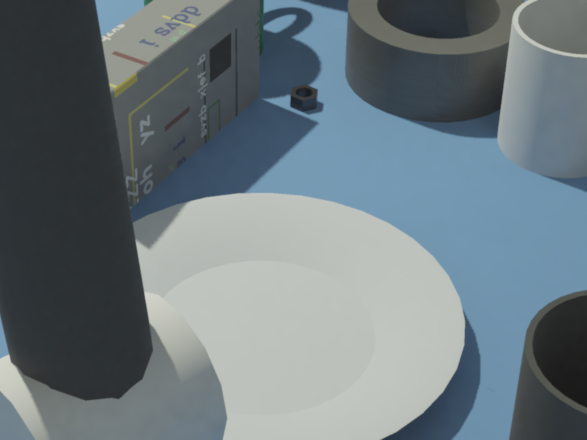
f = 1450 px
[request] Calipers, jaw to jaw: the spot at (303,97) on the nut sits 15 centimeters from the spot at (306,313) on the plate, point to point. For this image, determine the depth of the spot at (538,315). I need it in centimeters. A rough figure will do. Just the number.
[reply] 45
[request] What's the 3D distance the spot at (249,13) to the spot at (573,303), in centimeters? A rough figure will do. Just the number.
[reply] 26
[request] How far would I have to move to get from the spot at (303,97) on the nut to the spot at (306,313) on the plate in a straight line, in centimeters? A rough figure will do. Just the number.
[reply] 15
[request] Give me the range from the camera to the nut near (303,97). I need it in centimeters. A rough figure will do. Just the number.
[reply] 68
